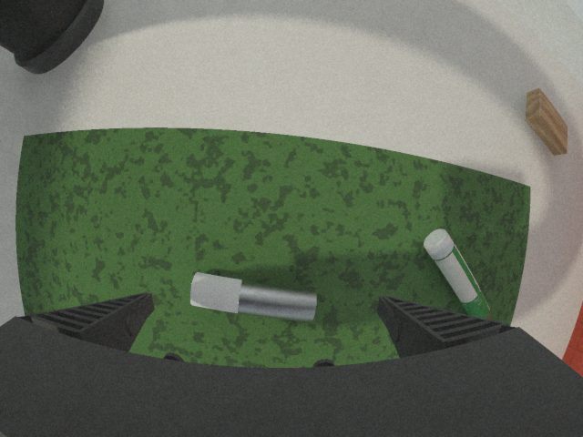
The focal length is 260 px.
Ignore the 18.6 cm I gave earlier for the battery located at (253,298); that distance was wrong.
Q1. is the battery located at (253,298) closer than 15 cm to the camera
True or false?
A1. True

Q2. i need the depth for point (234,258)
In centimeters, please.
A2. 14.2 cm

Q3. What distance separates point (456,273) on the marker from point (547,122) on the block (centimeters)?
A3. 17.8 cm

